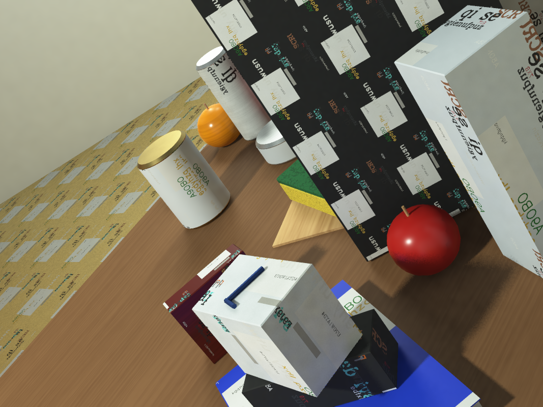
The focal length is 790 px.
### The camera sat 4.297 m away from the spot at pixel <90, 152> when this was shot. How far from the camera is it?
4.297 m

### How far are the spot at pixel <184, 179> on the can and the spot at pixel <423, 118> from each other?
0.382 m

